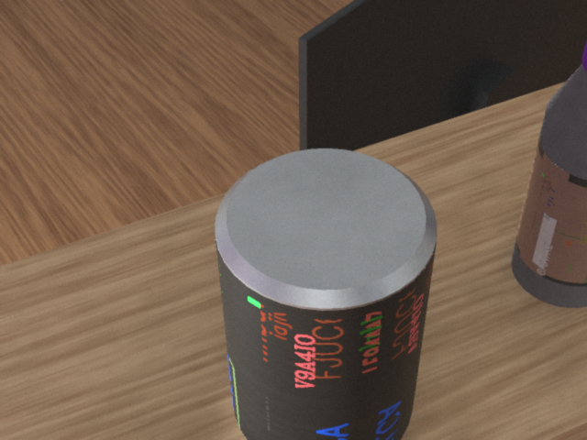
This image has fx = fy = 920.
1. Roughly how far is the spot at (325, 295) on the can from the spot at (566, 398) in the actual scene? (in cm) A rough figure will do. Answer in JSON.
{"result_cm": 15}
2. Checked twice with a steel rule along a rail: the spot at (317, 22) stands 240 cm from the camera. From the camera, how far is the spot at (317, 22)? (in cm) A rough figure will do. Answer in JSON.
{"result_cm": 240}
